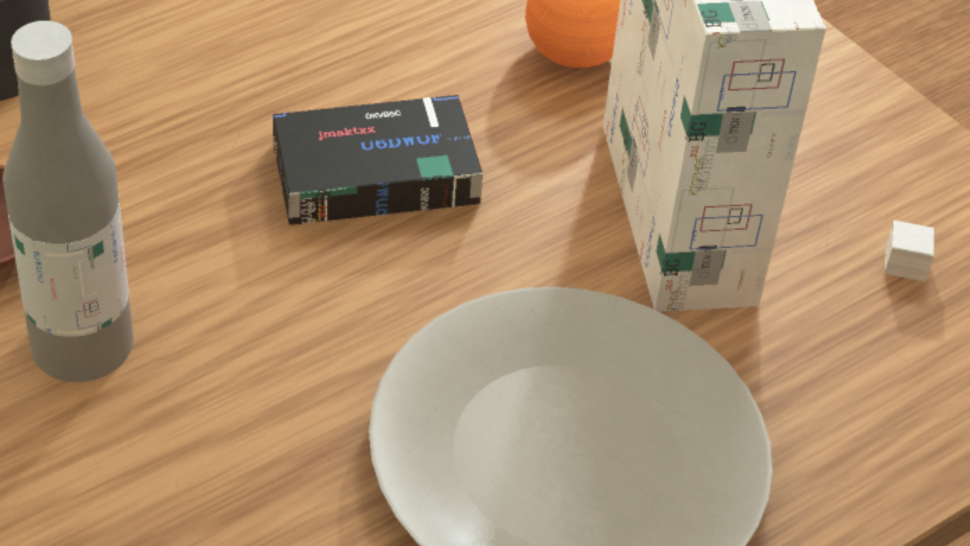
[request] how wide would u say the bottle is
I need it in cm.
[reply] Somewhere near 5.9 cm.
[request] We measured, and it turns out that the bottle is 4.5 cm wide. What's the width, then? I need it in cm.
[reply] I'll go with the given 4.5 cm.
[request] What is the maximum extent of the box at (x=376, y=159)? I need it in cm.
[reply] It's 9.5 cm long.
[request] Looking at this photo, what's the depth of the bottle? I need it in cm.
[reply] 72.4 cm.
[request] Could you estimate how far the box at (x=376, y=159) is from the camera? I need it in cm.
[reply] The depth is 86.5 cm.
